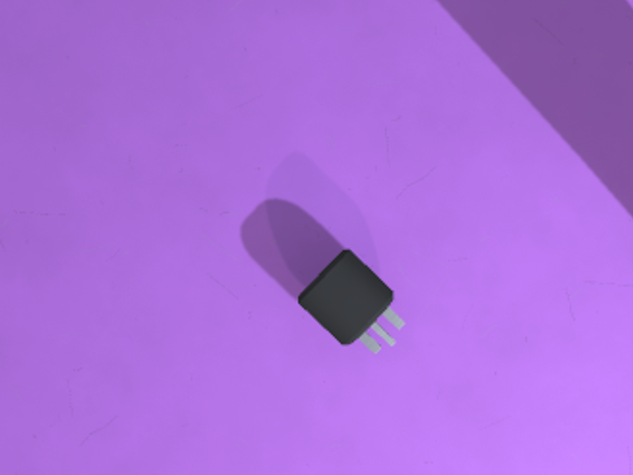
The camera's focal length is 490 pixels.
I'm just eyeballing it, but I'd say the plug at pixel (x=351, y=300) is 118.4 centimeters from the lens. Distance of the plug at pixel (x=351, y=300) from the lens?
Estimated at 28.6 centimeters.
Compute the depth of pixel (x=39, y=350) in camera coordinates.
About 33.1 centimeters from the camera.
